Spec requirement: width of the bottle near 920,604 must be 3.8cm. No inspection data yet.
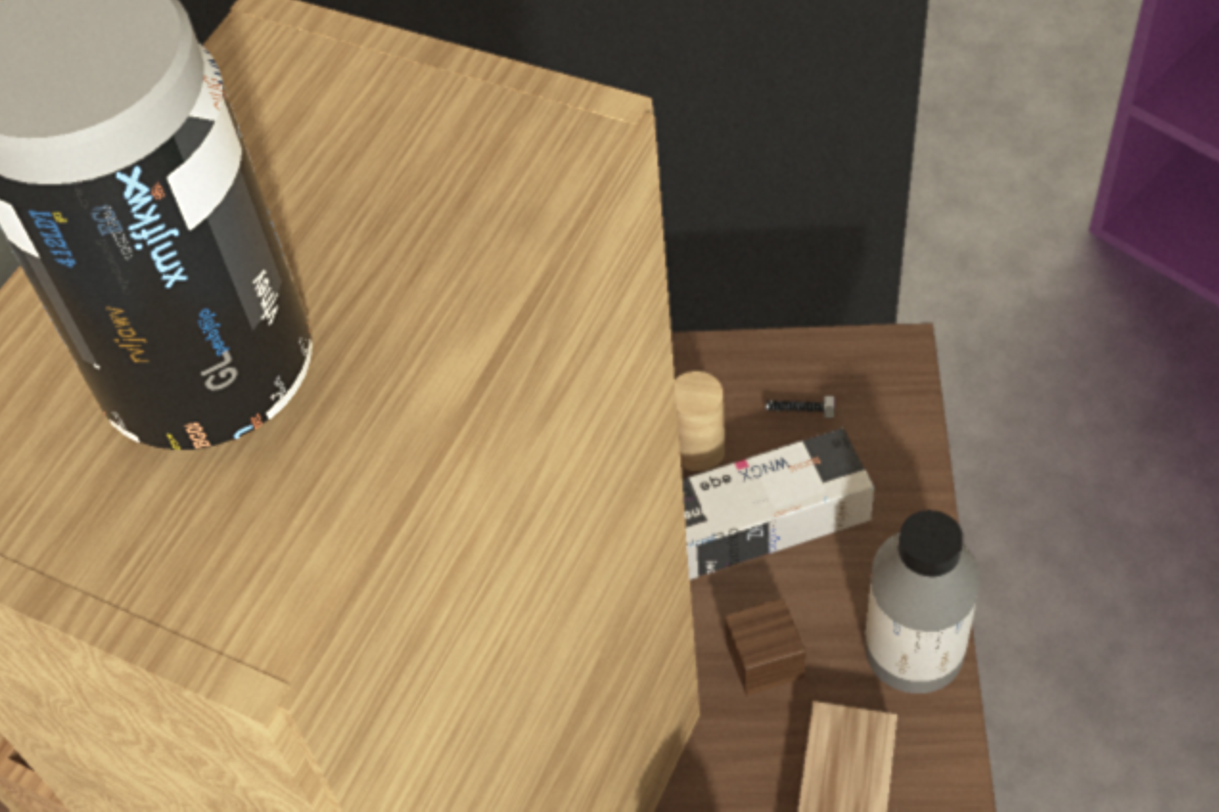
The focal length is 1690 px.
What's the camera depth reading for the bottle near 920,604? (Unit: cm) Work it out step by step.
Physical span ≈ 5.0 cm
Endpoints: (871, 595), (974, 607)
Apparent span = √((974 − 871)² + (607 − 595)²) = 104 px
Depth = focal length × physical span / apparent span = 1690 × 5.0 / 104 = 81.2 cm
